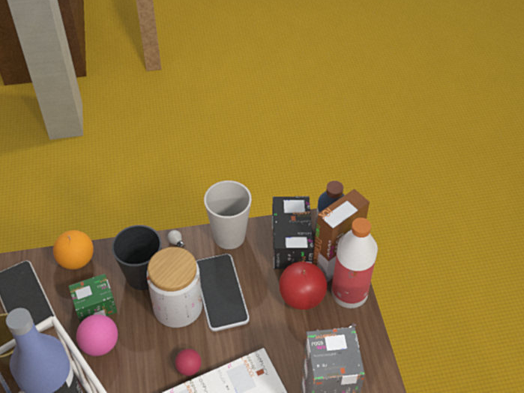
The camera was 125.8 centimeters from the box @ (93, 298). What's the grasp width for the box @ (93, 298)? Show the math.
Distance ≈ 125.8 cm, as given
Edge pixels: (74, 305), (111, 293)
Apparent size = √((111 - 74)² + (305 - 293)²) = 39 px
Focal length ≈ 750 px
True size = distance × apparent size / focal length = 125.8 × 39 / 750 = 6.5 cm
